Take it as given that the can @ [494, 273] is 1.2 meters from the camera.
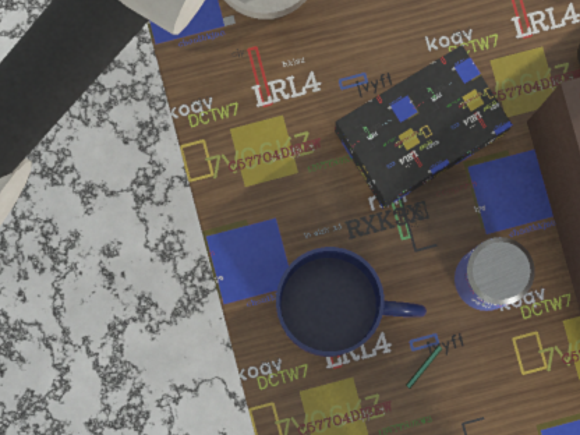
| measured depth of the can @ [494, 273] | 1.2 meters |
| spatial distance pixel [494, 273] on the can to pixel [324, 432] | 0.18 meters |
